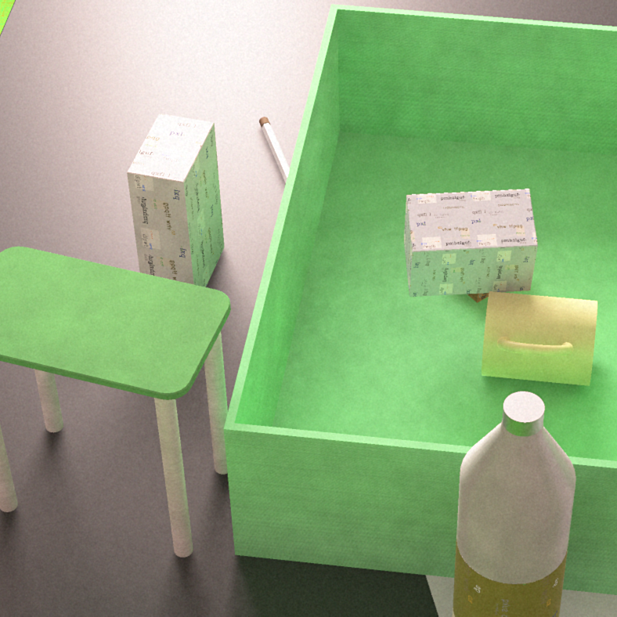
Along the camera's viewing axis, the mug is 1.7m out.
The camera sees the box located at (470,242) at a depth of 1.7m.
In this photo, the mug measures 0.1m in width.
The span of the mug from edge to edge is 0.1m.
